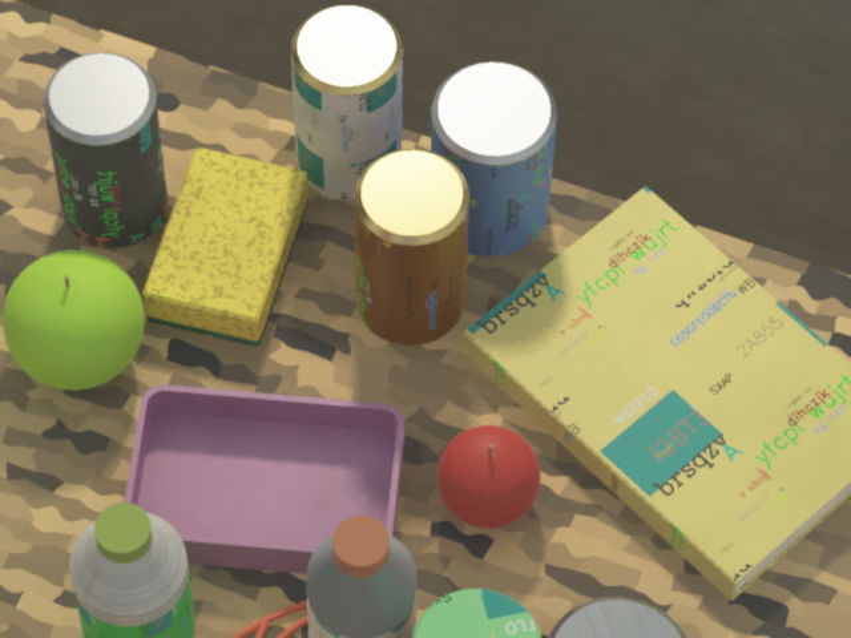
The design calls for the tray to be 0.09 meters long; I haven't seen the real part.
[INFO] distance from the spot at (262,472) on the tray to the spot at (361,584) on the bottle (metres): 0.19
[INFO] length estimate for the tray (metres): 0.16
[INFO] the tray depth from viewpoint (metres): 1.75
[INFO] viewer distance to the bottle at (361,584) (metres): 1.58
